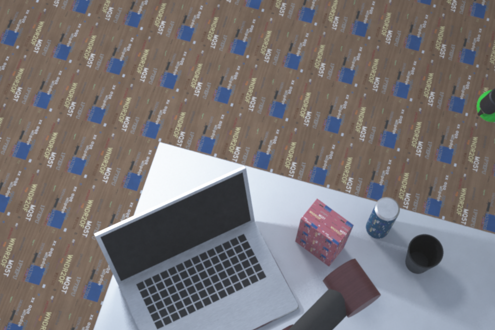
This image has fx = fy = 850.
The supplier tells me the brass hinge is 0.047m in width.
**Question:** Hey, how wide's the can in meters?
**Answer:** 0.05m

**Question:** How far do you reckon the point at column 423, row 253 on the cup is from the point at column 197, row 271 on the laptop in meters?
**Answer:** 0.51m

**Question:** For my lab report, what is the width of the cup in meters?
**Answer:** 0.09m

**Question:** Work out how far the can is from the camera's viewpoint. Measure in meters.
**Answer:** 1.79m

